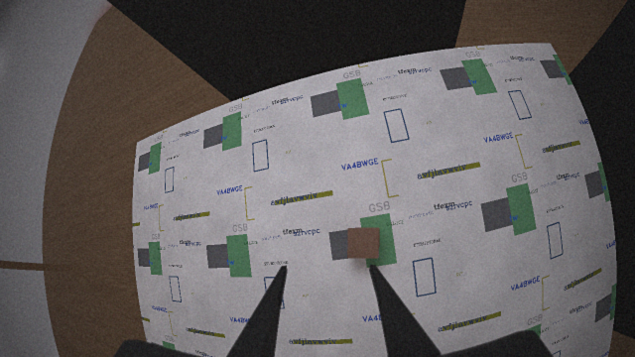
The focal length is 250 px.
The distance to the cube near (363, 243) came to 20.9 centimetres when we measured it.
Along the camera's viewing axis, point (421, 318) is 20.3 centimetres out.
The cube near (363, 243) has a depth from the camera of 20.9 centimetres.
